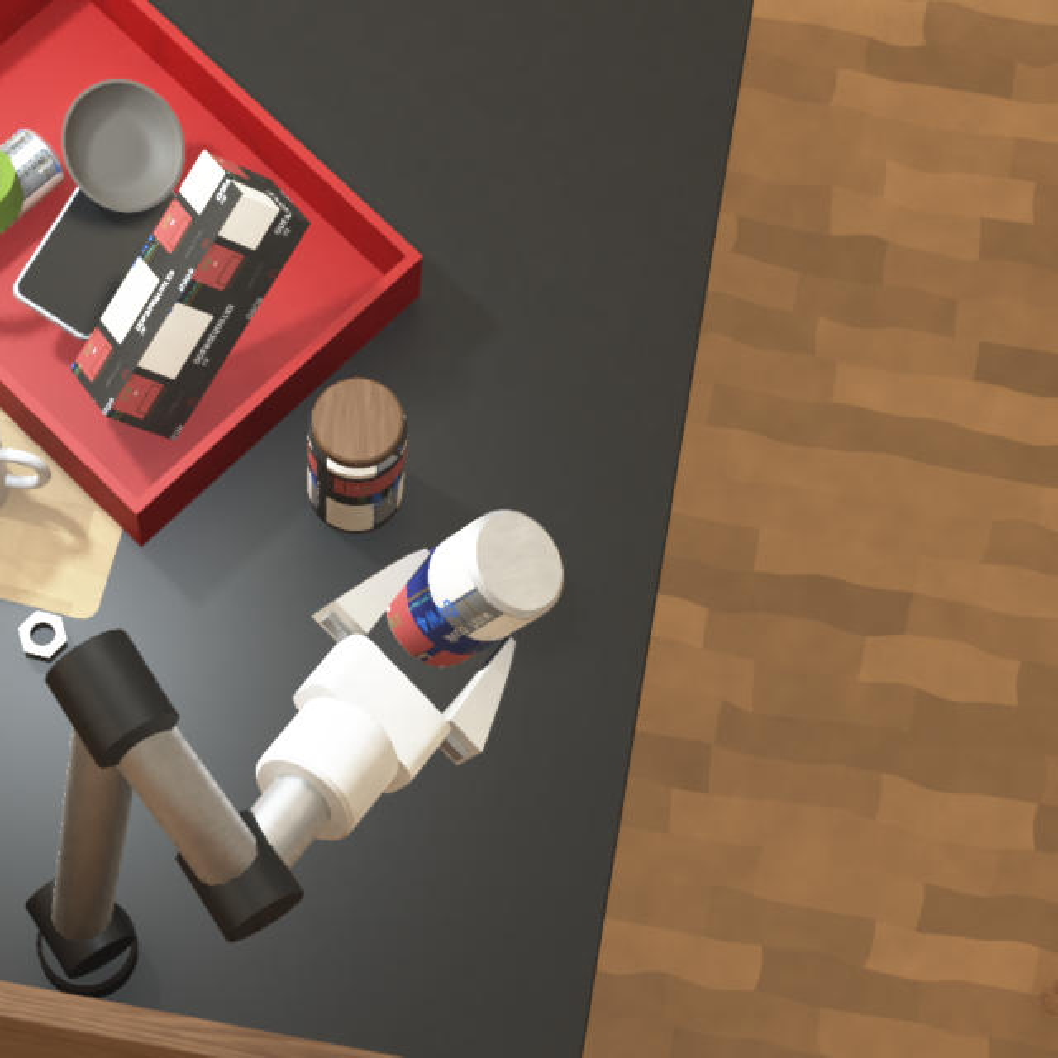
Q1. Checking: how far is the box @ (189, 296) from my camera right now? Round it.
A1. Around 2.4 m

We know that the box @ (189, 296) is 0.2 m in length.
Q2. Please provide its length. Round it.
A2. 0.2 m

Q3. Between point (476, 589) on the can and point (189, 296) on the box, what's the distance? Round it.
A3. Around 0.4 m

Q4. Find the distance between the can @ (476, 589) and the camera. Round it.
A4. Around 2 m

